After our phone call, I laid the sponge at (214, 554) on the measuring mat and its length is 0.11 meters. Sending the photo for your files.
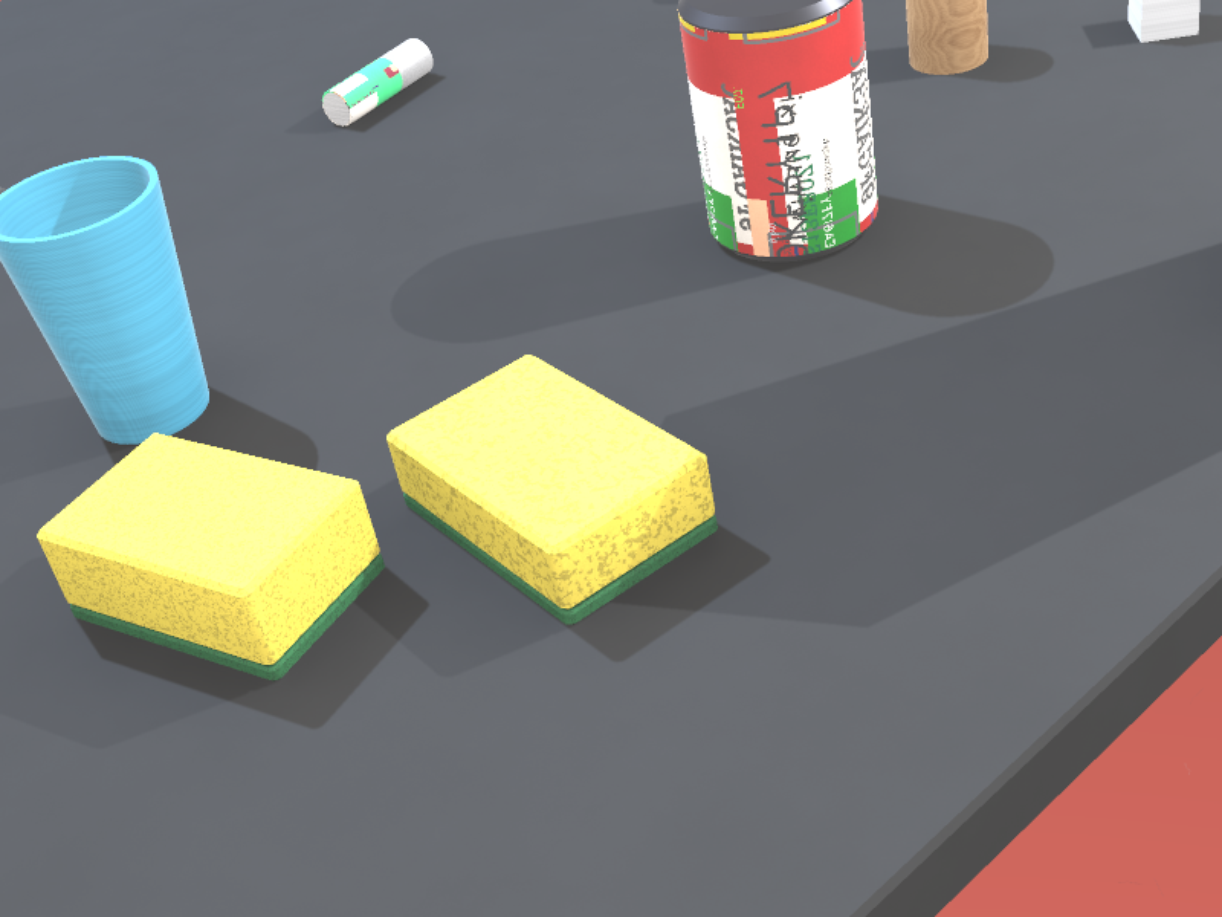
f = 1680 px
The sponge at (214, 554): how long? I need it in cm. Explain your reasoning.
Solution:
Actual size = 11.0 cm (from the question)
There's nothing to calculate: the length is 11.0 cm.
